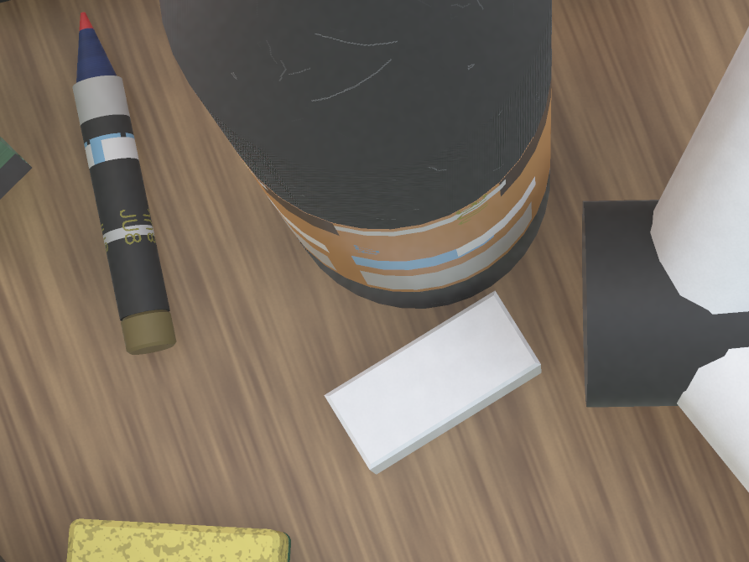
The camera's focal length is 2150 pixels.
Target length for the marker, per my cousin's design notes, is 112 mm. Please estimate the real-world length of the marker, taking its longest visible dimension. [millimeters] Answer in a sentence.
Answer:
It comes to about 116 mm.
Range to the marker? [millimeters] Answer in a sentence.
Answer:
I'd estimate 692 mm.
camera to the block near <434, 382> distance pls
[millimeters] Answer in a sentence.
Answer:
It's roughly 672 mm from the lens.
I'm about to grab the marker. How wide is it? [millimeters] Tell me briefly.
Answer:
roughly 16 mm
